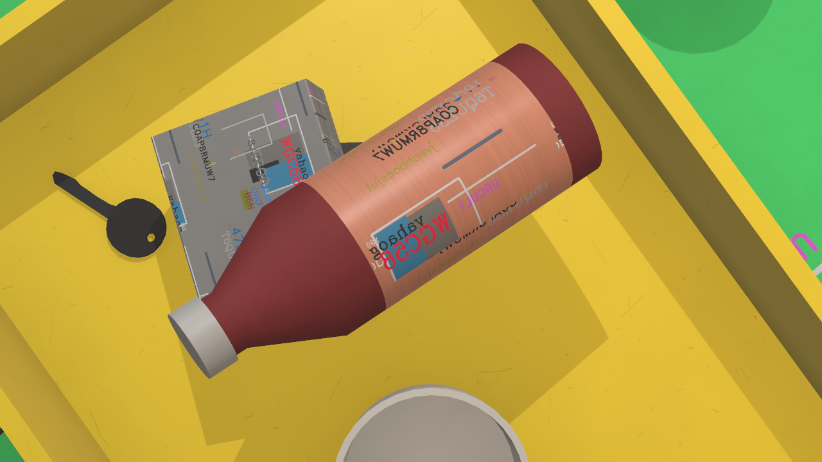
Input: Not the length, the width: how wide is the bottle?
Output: 0.06 metres
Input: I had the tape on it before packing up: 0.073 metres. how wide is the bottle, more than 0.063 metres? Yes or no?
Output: yes
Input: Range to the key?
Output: 1.077 metres
